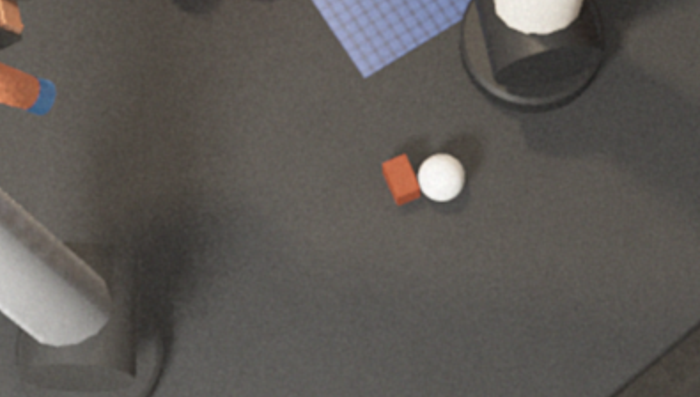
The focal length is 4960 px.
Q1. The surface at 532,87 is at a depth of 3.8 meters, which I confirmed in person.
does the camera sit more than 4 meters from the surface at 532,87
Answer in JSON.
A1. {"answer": false}

